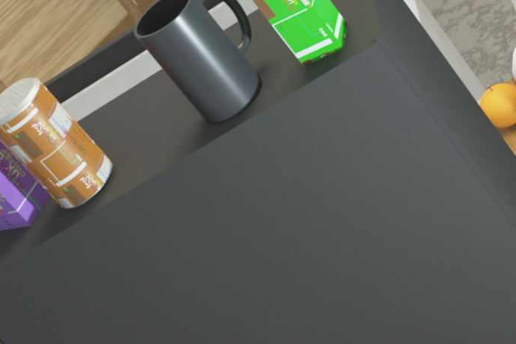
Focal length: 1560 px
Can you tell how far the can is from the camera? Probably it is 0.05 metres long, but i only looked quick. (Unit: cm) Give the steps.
True span: about 13.4 cm
Endpoints: (2, 91), (96, 195)
Span in the image = sqrt((96 - 2)^2 + (195 - 91)^2) = 140 px
Distance from the camera = focal length * true span / span in the image = 1560 * 13.4 / 140 = 149.3 cm
